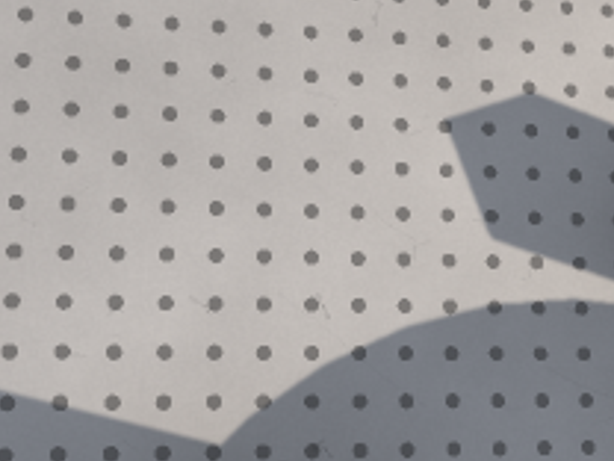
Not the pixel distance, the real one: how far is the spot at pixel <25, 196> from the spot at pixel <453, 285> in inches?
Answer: They're about 3.2in apart.
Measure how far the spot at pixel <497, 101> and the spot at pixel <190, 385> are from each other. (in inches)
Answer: About 3.2in.
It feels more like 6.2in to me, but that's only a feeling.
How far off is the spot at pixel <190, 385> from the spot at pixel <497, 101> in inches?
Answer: Straight line: 3.2in.
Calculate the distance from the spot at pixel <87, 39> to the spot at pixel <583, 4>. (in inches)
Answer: approx 4in
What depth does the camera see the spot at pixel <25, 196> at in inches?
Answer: Estimated at 6.7in.
